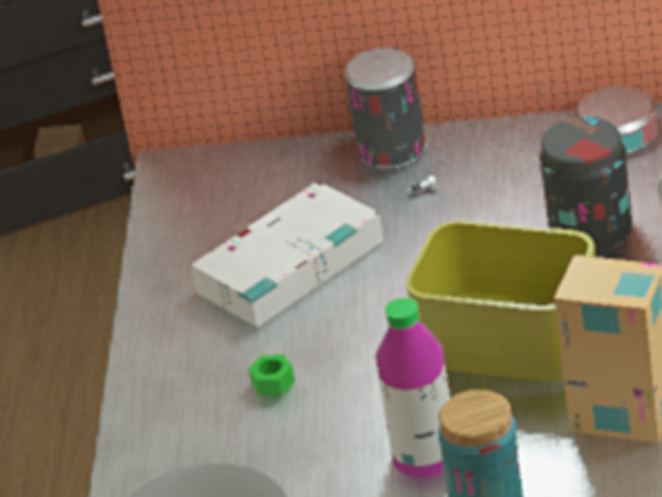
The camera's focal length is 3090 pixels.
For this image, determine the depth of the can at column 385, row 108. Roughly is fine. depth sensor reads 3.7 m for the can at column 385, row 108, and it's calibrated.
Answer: 3.7 m
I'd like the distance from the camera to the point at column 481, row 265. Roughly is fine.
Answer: roughly 3.5 m
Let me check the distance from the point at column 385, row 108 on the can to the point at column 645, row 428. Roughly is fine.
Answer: roughly 0.6 m
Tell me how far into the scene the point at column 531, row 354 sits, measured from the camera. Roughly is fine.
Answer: roughly 3.4 m
